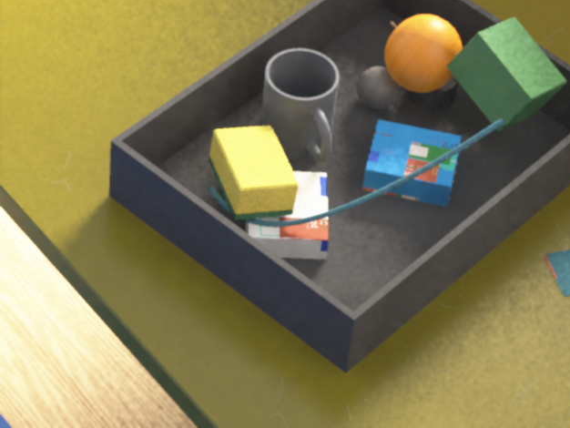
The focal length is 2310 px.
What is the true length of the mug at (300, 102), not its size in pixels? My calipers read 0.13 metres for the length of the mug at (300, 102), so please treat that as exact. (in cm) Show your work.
Actual size: about 13.0 cm (from the question)
There's nothing to calculate: the length is 13.0 cm.
